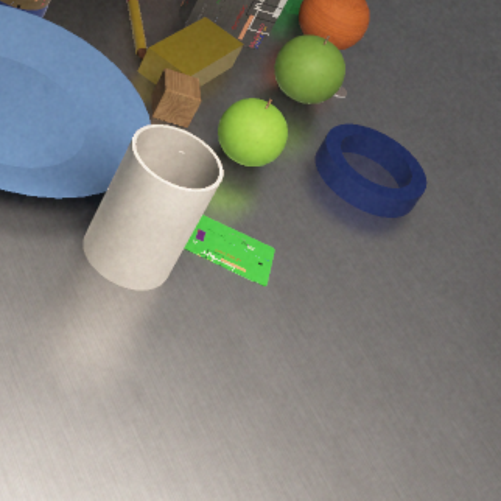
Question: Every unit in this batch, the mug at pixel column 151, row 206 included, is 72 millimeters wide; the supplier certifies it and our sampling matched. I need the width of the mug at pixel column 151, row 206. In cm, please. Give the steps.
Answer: Physical span = 7.2 cm (your figure)
No estimate is needed, so the answer is 7.2 cm.
